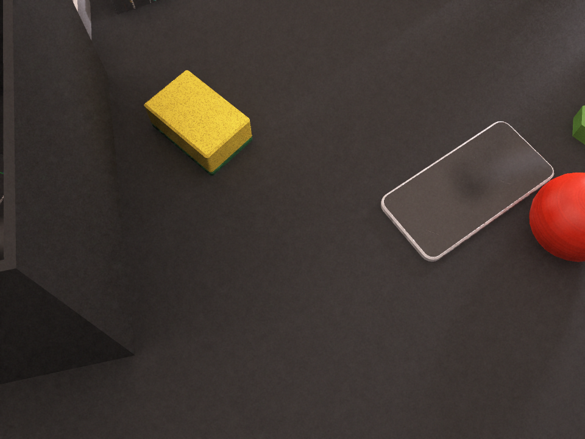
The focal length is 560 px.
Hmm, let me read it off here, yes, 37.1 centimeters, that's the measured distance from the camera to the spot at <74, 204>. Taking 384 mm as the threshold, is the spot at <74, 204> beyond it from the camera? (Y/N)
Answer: N
